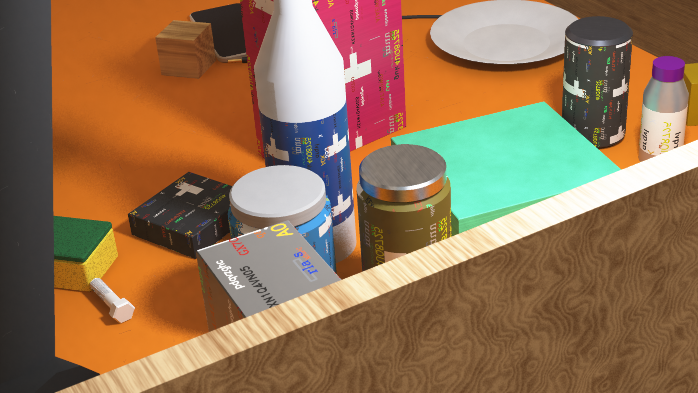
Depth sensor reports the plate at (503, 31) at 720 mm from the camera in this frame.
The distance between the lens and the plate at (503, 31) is 720 mm.
